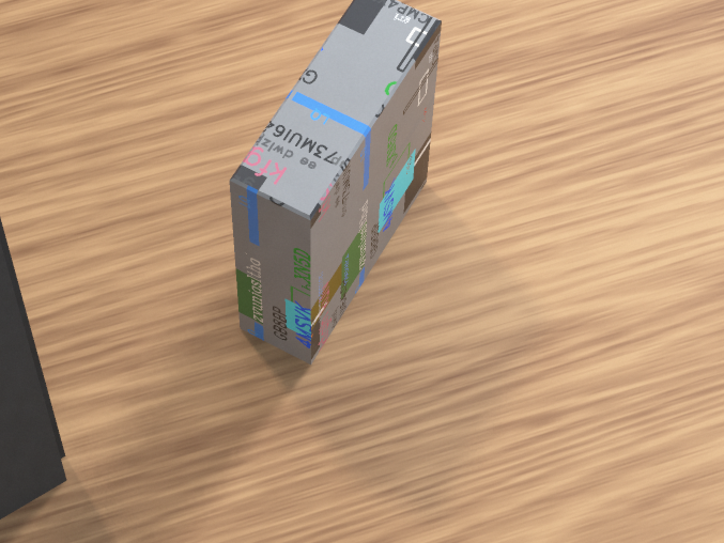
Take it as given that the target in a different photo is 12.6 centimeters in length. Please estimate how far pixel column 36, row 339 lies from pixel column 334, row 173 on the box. 12.5 centimeters.
